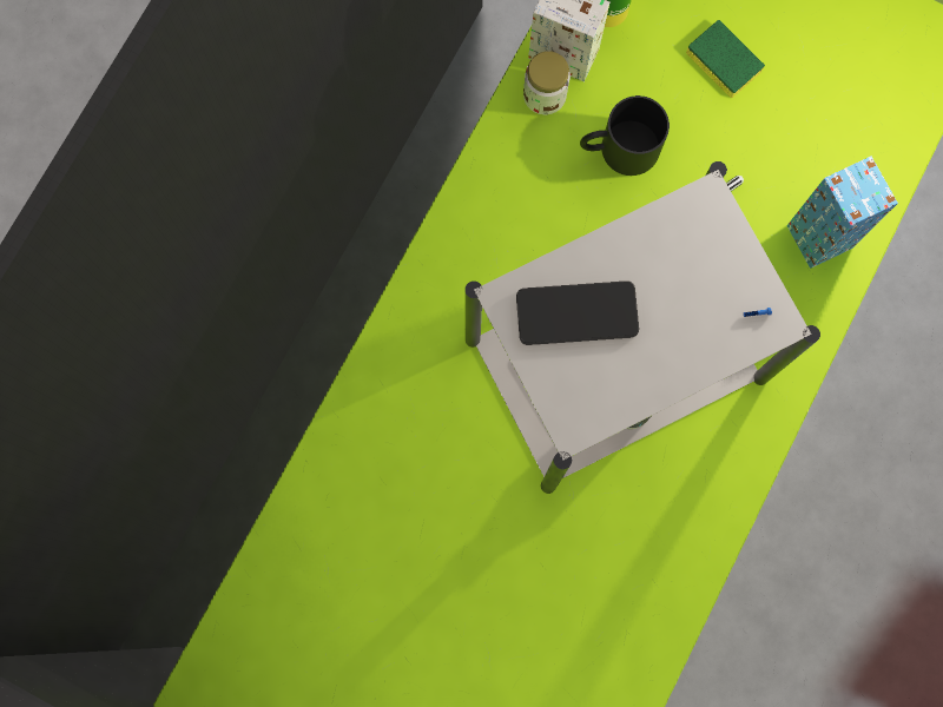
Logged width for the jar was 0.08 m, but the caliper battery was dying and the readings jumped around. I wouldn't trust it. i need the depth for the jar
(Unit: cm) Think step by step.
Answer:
Physical size ≈ 6.1 cm
Edge pixels: (524, 79), (567, 85)
Size in pixels = √((567 − 524)² + (85 − 79)²) = 43 px
Focal length ≈ 1390 px
Depth = focal length × physical size ÷ size in pixels = 1390 × 6.1 ÷ 43 = 197.2 cm
